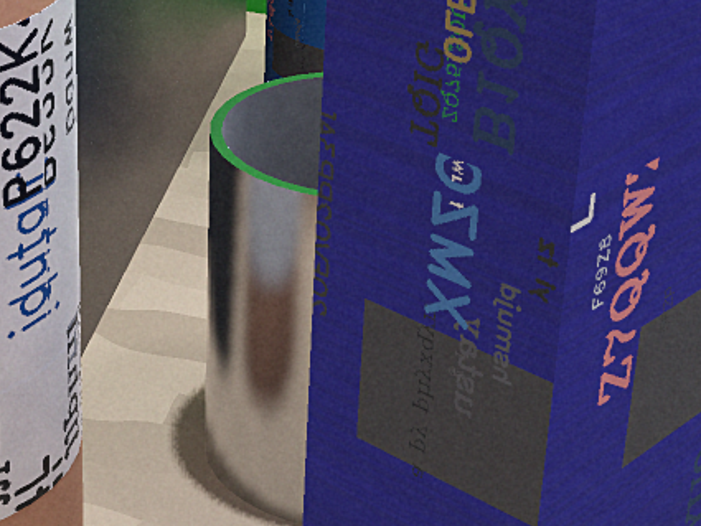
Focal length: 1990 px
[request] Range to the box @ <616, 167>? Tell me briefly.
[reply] It's 370 millimetres away.
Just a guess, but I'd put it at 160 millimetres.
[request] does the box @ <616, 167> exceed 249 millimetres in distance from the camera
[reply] Yes
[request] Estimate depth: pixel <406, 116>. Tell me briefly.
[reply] About 381 millimetres from the camera.
